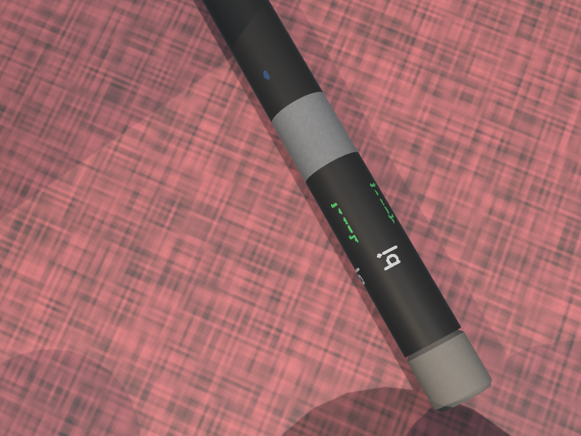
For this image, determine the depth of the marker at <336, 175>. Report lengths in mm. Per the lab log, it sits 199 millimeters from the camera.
199 millimeters
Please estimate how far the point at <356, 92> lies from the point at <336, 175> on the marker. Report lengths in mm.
28 millimeters
